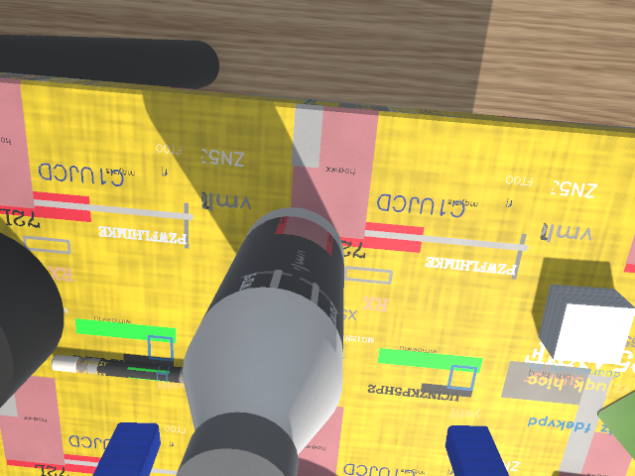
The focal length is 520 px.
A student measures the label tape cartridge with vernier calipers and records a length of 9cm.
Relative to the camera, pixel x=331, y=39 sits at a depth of 100cm.
